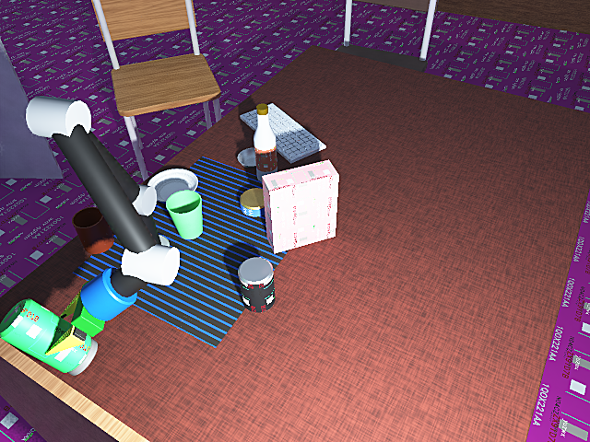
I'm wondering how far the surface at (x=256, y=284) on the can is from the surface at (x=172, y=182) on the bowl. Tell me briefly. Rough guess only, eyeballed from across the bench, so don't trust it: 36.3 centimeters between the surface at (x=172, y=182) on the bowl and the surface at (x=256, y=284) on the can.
About 53.1 centimeters apart.
